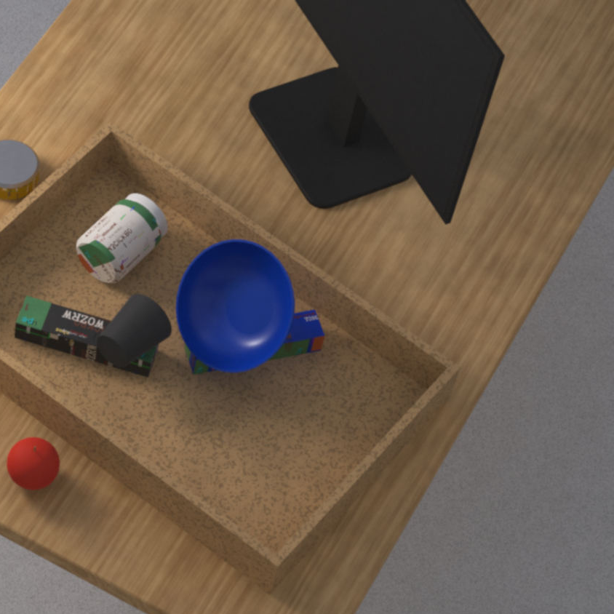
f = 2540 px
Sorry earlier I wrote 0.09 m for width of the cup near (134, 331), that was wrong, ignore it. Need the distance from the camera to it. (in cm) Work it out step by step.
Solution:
Actual size ≈ 6.2 cm
Endpoints: (116, 315), (150, 349)
Size in the image = √((150 - 116)² + (349 - 315)²) = 48 px
Distance from the camera = focal length × actual size / size in the image = 2540 × 6.2 / 48 = 328.1 cm
